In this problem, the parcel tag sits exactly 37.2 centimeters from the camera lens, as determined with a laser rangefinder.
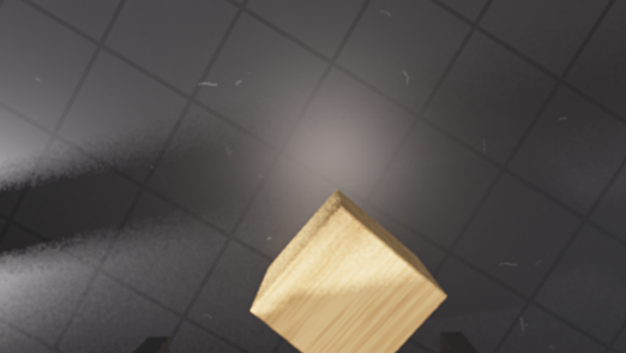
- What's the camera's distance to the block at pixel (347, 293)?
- 15.1 centimeters
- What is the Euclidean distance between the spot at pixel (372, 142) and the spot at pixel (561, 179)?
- 9.7 centimeters
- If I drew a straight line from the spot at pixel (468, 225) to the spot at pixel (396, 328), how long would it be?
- 7.6 centimeters
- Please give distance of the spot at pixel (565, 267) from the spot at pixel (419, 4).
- 15.1 centimeters
